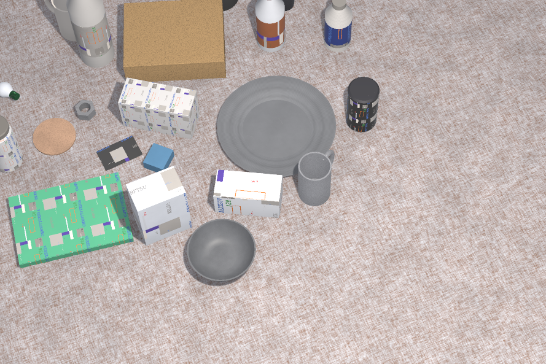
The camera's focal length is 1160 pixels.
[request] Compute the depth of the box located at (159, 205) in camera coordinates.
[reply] 2.25 meters
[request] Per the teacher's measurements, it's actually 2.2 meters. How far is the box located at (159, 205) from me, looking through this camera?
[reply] 2.2 meters
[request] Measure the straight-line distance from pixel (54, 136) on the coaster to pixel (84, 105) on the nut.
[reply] 0.09 meters
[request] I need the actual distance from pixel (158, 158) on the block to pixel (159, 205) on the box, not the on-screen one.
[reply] 0.21 meters
